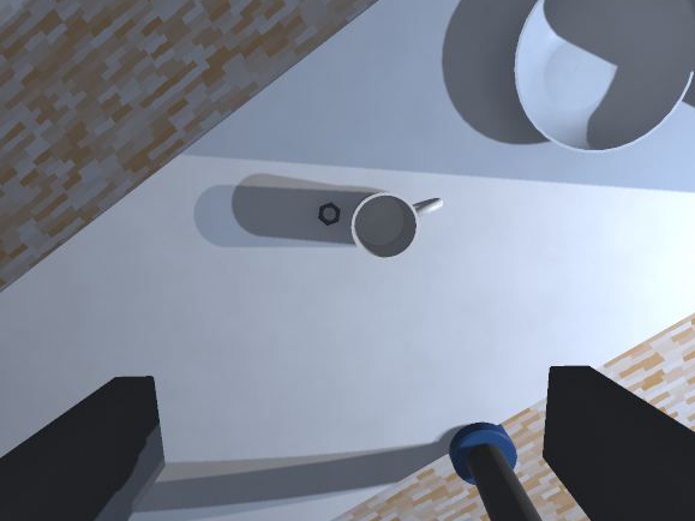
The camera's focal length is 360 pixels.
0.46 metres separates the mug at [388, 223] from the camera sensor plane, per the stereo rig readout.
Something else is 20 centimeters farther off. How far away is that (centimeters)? 66 centimeters
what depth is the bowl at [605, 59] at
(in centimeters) 42.3 centimeters
